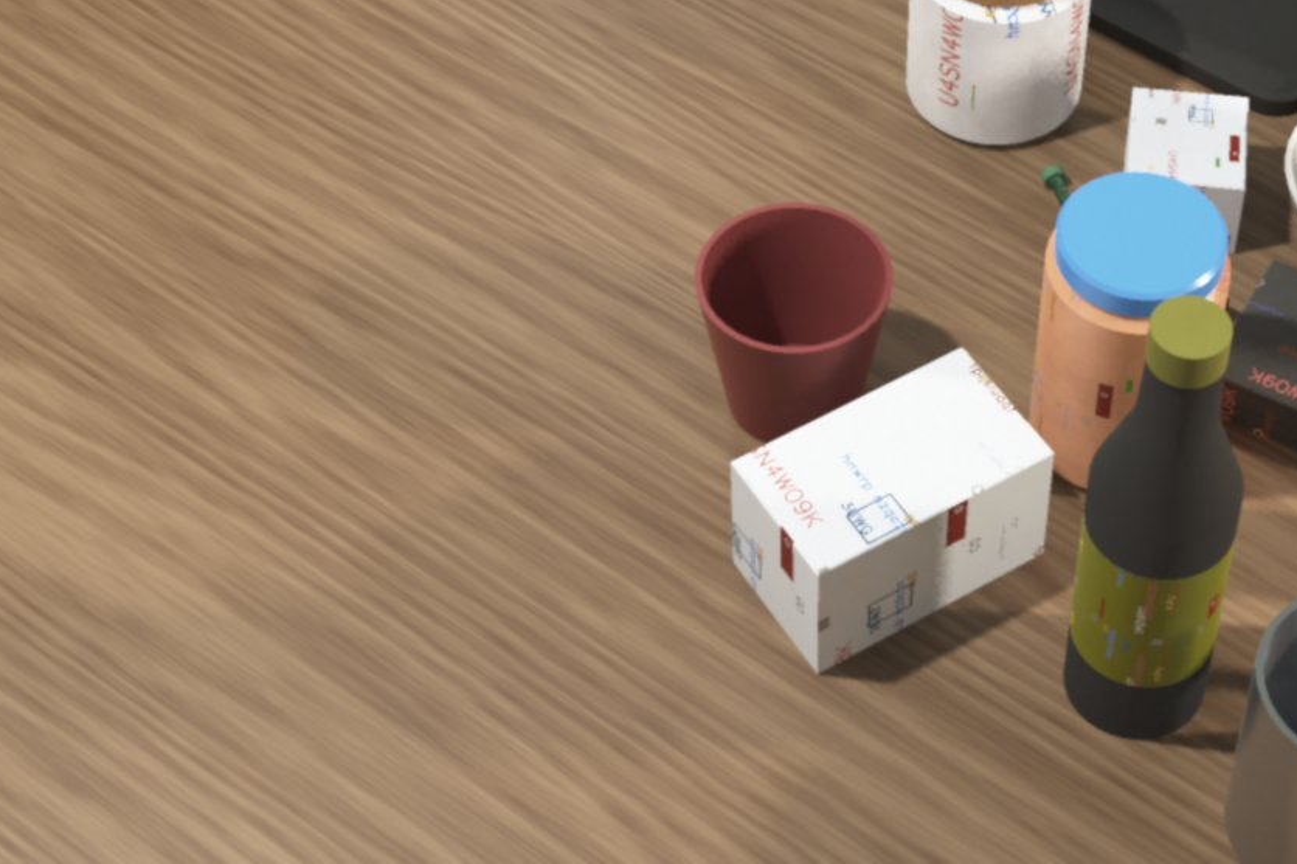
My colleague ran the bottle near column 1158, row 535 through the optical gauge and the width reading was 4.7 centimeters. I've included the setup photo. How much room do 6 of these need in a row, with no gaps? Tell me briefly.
That comes to 28.2 centimeters.
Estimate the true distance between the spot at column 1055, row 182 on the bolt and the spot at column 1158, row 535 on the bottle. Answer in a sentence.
A straight line from the spot at column 1055, row 182 on the bolt to the spot at column 1158, row 535 on the bottle would be 26.9 centimeters long.
